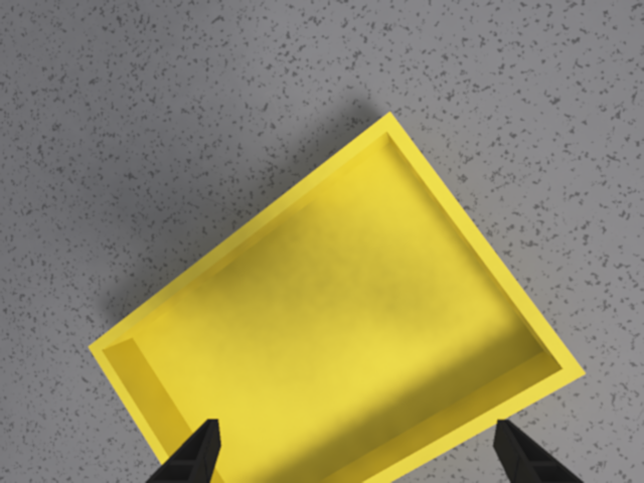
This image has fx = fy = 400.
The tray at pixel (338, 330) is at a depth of 19.3 cm.
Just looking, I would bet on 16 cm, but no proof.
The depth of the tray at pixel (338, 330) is 19.3 cm.
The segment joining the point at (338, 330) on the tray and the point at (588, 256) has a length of 11.3 cm.
